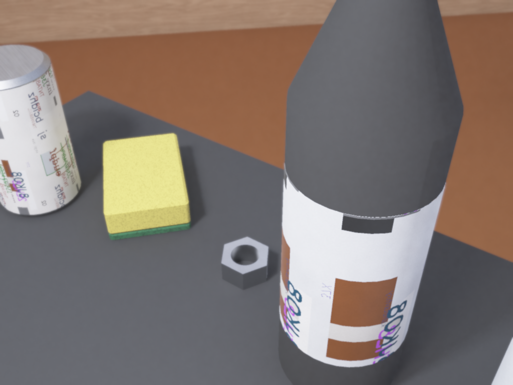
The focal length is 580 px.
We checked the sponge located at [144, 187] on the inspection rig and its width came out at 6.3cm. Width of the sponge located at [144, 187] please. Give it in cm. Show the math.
Real size = 6.3 cm, as given
There's nothing to calculate: the width is 6.3 cm.
